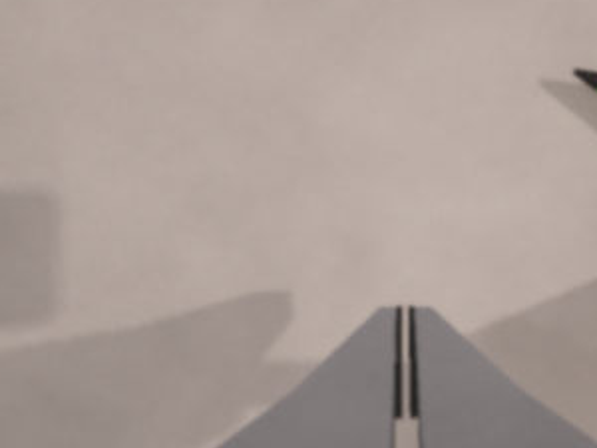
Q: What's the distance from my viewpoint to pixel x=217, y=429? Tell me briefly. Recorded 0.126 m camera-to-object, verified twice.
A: That's 0.126 m.
